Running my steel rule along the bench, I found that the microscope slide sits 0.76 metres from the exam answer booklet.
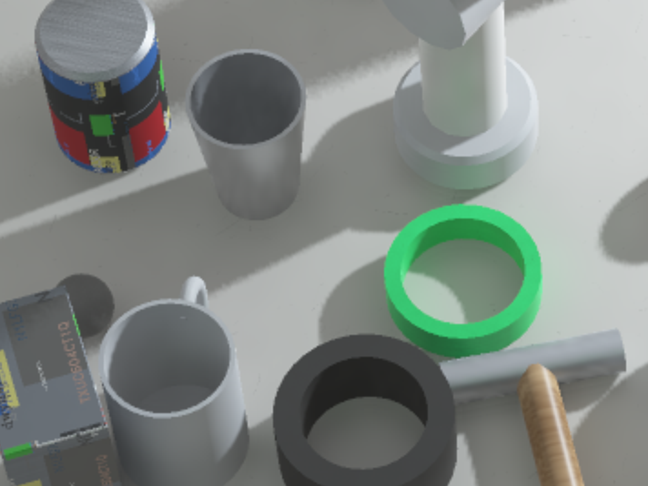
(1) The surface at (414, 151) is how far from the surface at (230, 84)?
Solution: 0.12 metres
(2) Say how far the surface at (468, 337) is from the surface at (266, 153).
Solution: 0.16 metres
